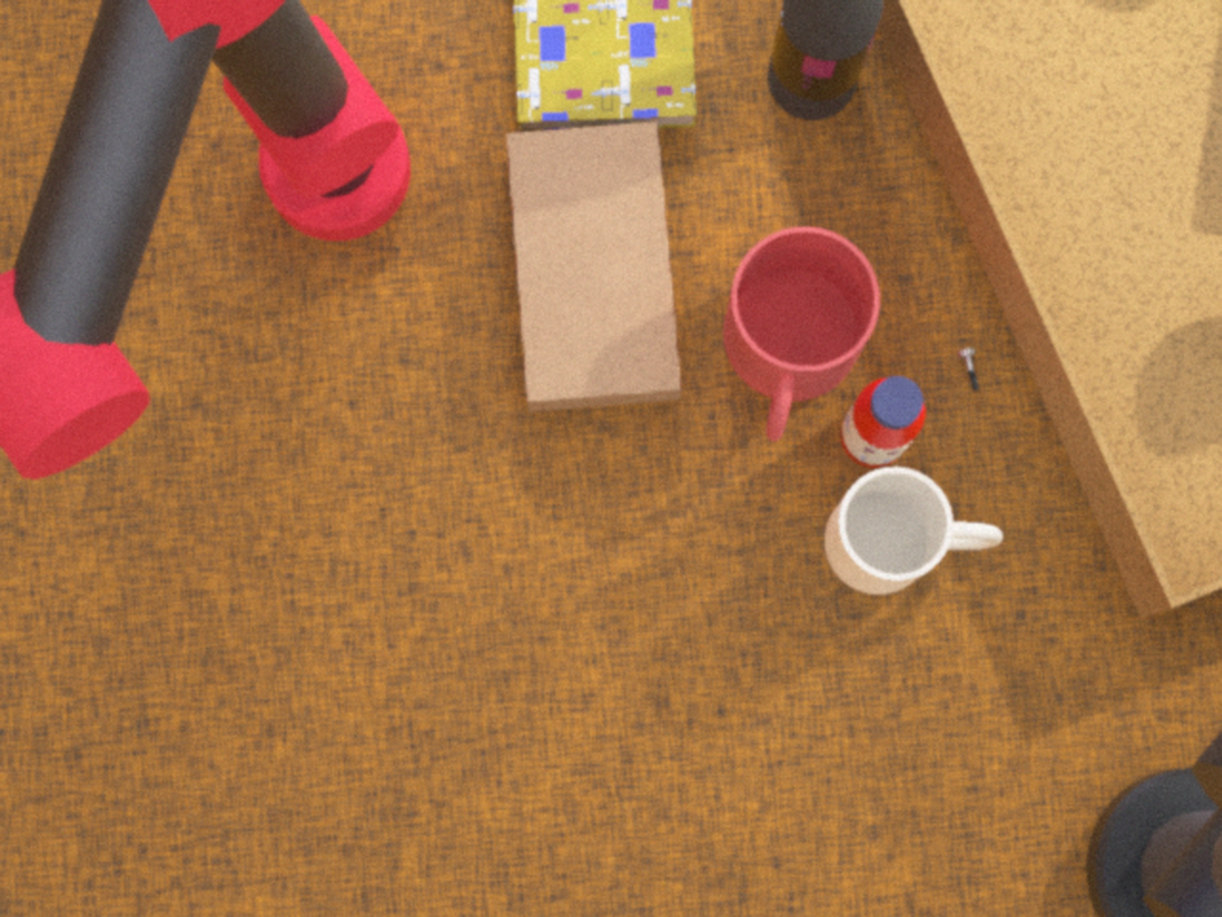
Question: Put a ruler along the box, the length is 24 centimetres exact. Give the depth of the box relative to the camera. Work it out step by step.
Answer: Real size ≈ 24.0 cm, as given
Edge pixels: (582, 129), (604, 403)
Apparent size = sqrt((604 - 582)^2 + (403 - 129)^2) = 275 px
Focal length ≈ 2100 px
Depth = focal length * real size / apparent size = 2100 * 24.0 / 275 = 183.3 cm
